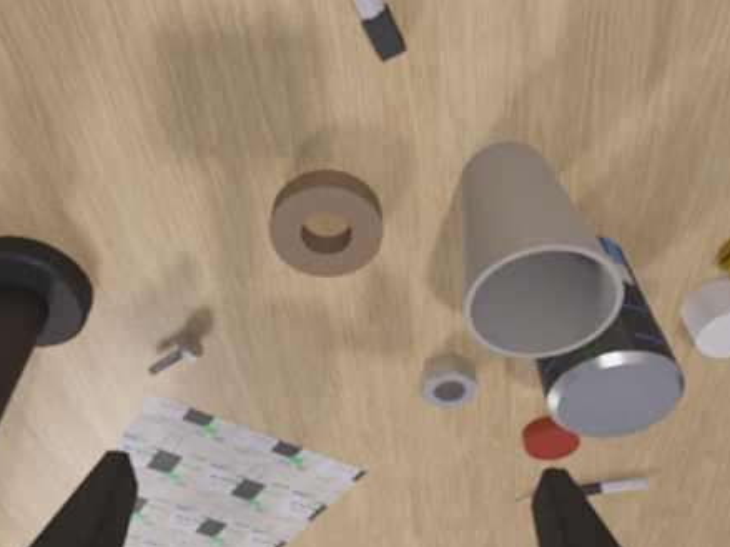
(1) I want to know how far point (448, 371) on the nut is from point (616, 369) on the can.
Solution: Approx. 6.2 in.
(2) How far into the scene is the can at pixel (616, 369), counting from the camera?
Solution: Approx. 14.6 in.
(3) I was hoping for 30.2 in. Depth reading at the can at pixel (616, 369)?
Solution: Approx. 14.6 in.
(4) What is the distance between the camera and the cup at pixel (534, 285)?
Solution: Approx. 15.3 in.
